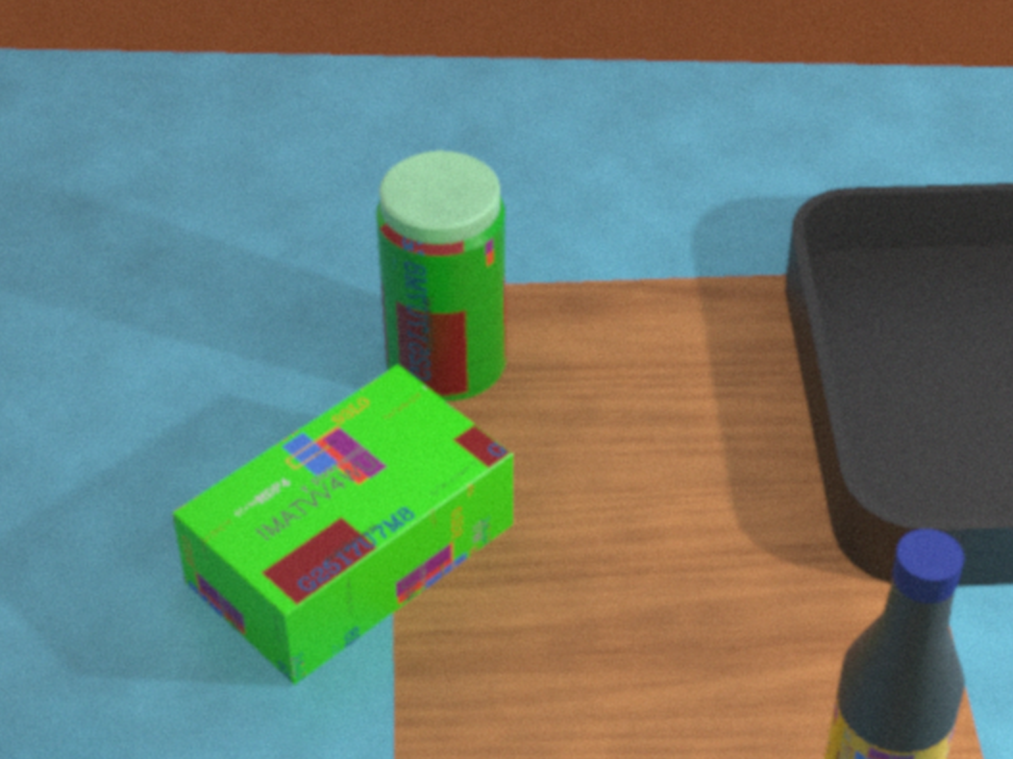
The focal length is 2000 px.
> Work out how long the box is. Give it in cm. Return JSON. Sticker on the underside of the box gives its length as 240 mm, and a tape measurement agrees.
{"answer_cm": 24}
